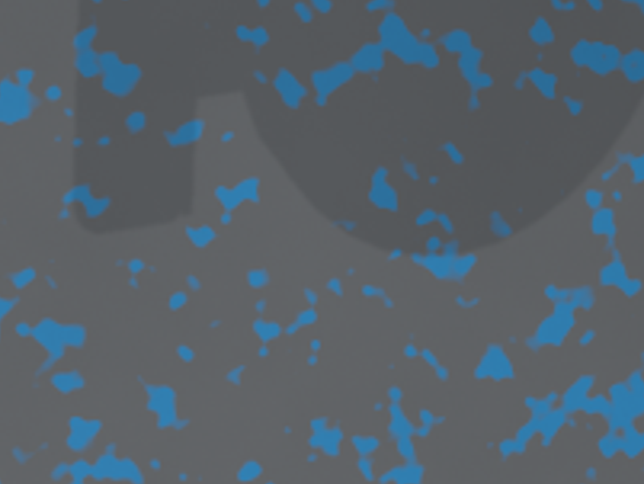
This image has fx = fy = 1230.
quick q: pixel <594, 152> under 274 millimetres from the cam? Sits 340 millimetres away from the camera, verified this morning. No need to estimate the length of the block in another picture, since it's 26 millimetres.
no
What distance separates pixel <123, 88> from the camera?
321 millimetres
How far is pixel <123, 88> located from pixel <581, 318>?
136 millimetres
